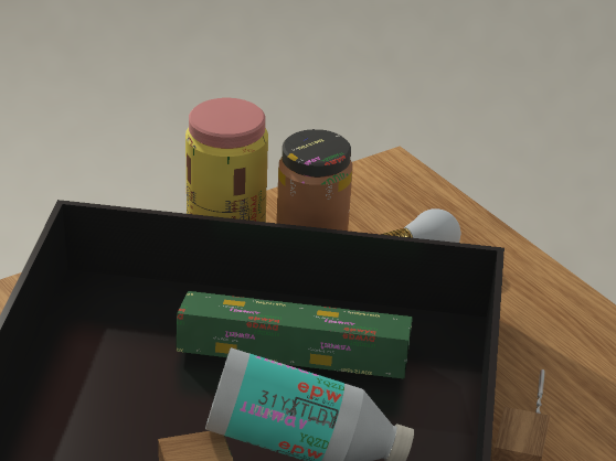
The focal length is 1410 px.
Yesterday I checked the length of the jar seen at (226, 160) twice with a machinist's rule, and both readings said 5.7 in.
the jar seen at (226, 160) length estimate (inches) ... 5.7
